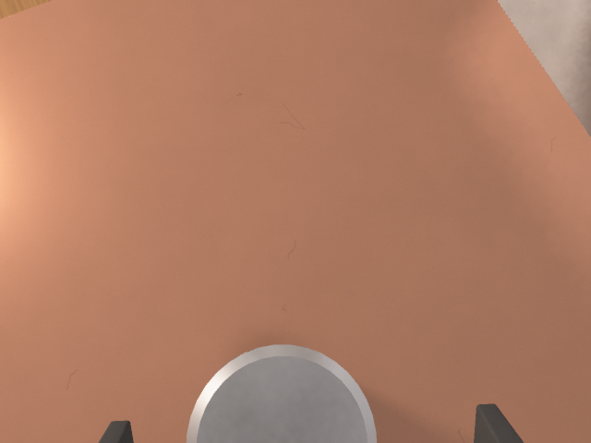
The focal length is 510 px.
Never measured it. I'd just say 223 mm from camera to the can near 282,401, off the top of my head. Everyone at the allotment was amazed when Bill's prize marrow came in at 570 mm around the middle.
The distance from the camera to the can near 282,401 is 175 mm.
